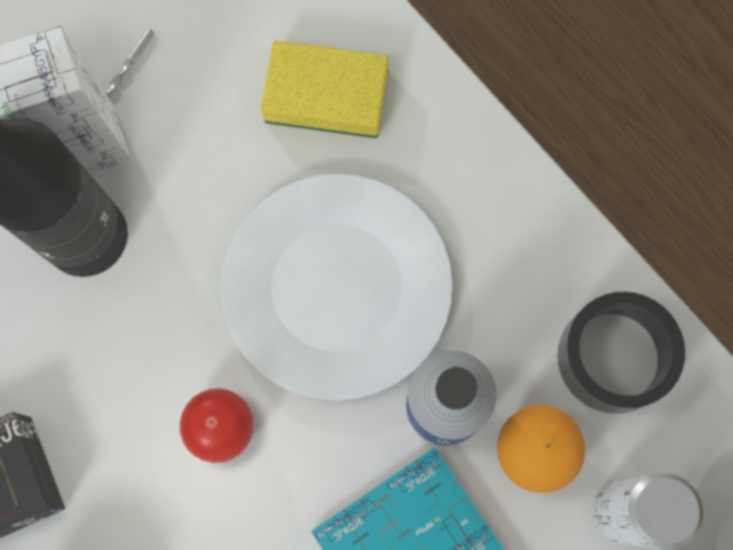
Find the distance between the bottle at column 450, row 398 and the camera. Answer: 749 mm
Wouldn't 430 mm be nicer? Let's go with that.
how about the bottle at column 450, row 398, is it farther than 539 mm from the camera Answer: yes
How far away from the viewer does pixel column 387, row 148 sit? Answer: 937 mm
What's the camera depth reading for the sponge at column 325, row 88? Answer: 916 mm
